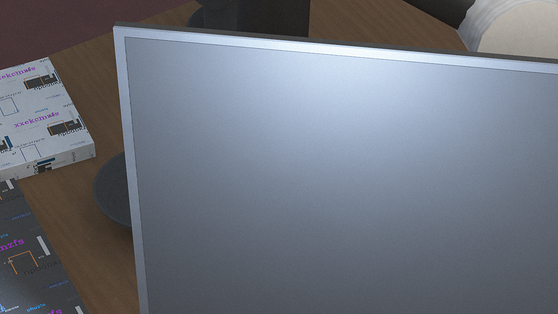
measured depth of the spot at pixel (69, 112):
2.01 m
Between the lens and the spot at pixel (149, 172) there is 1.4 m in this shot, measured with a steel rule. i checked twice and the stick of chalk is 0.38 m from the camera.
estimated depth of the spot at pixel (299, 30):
1.48 m
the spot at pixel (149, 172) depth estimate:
1.4 m
